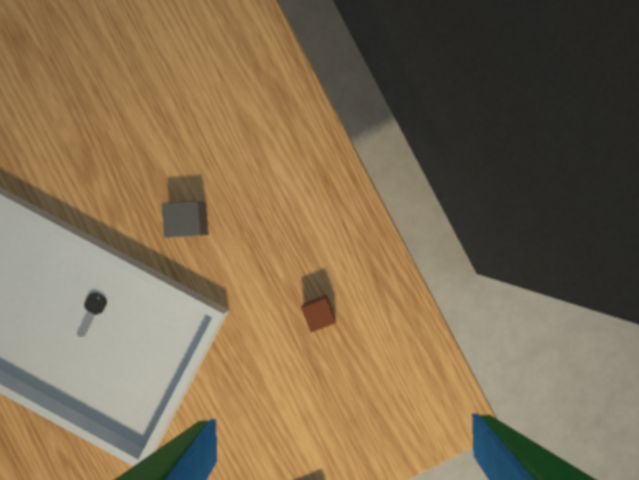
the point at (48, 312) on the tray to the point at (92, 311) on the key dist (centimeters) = 4.5
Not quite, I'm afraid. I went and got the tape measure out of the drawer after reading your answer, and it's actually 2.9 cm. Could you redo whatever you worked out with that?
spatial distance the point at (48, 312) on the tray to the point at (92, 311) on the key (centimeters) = 2.9
